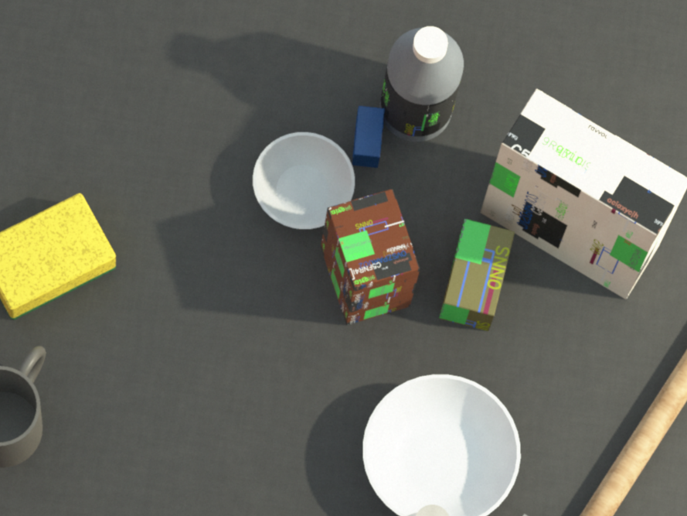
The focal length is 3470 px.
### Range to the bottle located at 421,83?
3.11 meters

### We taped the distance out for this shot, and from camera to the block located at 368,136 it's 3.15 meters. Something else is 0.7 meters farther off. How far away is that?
3.85 meters

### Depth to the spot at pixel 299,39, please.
3.21 meters

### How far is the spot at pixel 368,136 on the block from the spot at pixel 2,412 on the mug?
0.41 meters

